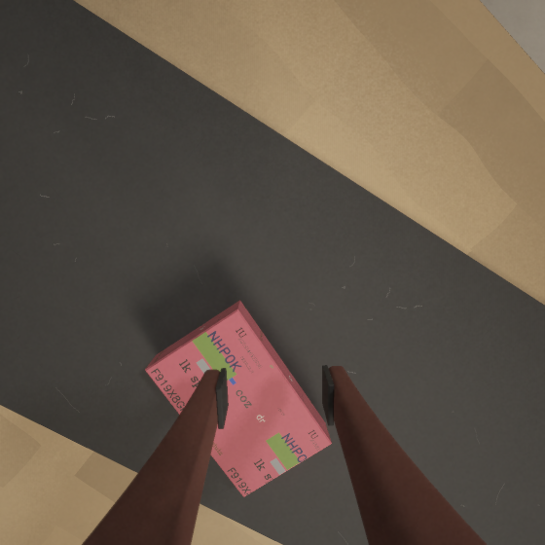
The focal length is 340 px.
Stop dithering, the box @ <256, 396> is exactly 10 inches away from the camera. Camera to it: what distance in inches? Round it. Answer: 10
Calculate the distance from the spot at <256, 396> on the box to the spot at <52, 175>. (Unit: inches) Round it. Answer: 9
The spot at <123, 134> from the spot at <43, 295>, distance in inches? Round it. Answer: 5
